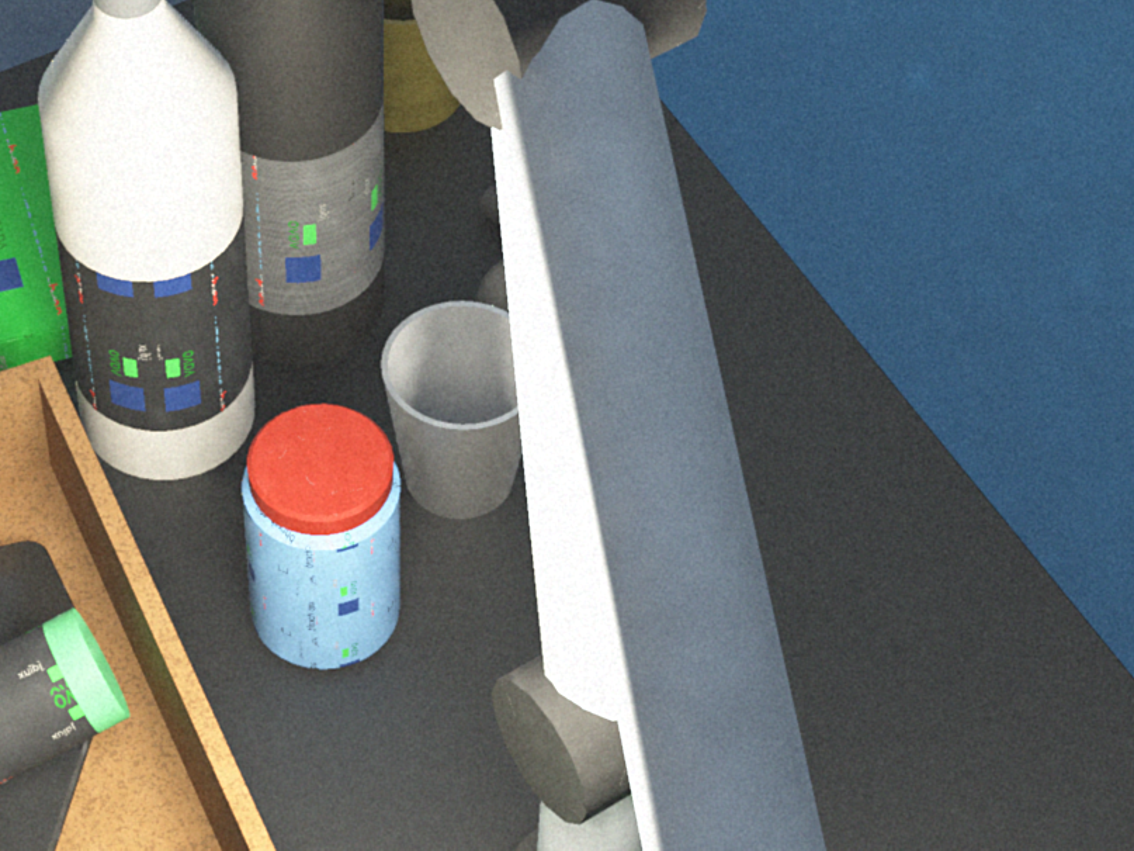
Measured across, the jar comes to 0.07 metres.
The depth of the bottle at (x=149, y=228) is 1.39 metres.
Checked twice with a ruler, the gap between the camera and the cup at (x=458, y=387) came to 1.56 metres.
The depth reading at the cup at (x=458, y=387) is 1.56 metres.
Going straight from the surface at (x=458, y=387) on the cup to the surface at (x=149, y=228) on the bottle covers 0.22 metres.
